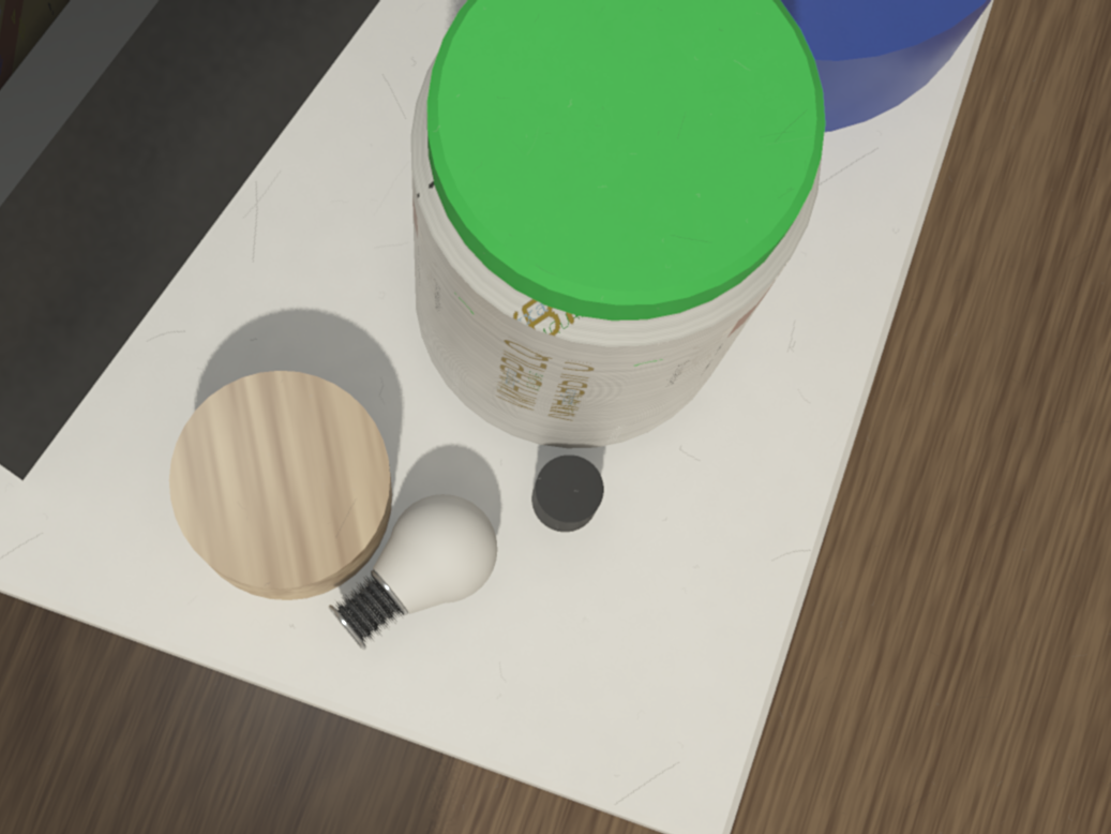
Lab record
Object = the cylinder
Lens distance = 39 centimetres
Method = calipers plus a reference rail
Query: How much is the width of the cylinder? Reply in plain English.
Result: 5 centimetres
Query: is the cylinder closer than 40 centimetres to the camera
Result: Yep.
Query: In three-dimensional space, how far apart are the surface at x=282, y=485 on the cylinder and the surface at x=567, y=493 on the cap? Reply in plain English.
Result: Straight line: 6 centimetres.
